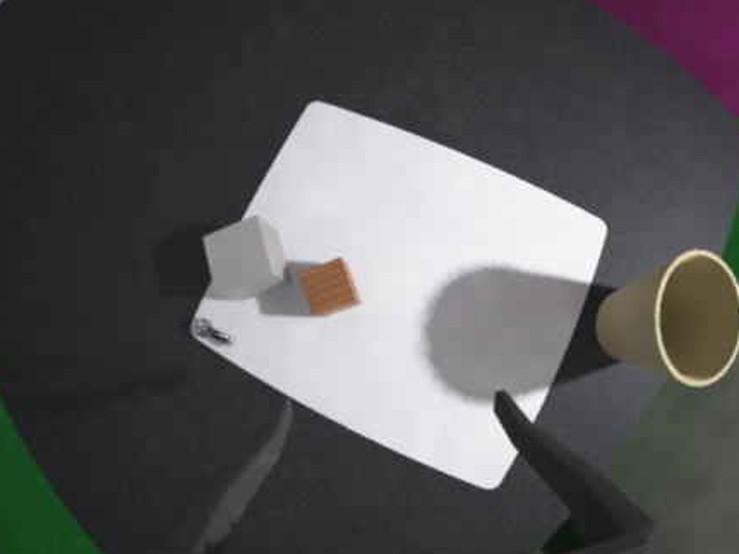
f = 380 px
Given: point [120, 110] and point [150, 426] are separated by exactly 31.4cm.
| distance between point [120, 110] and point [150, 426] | 31.4cm. |
